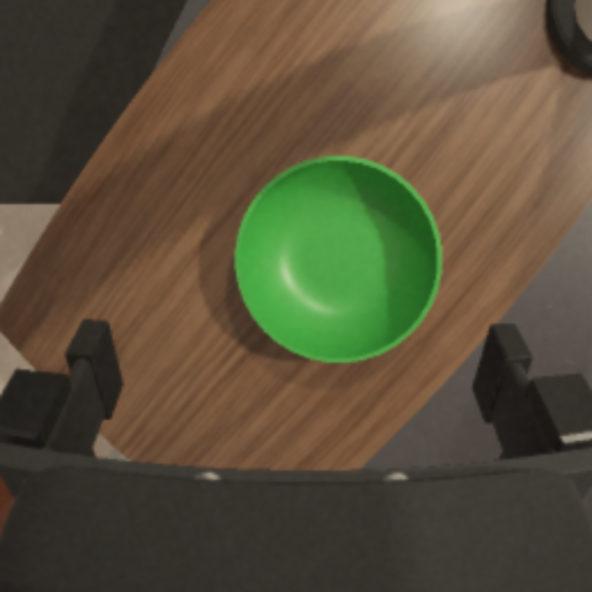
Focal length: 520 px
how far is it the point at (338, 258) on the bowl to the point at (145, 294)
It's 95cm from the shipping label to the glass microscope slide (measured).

15cm

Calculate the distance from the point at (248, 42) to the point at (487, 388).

32cm

